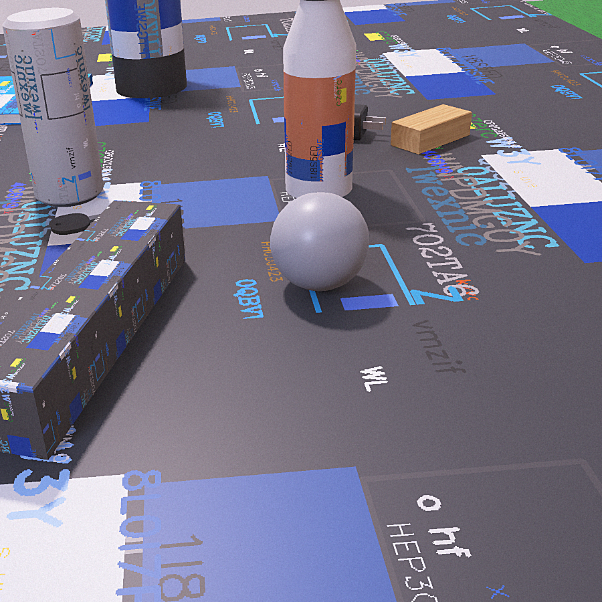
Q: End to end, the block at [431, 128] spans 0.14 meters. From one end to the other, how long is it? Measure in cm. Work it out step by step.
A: Physical size = 14.0 cm (given)
No estimate is needed, so the answer is 14.0 cm.
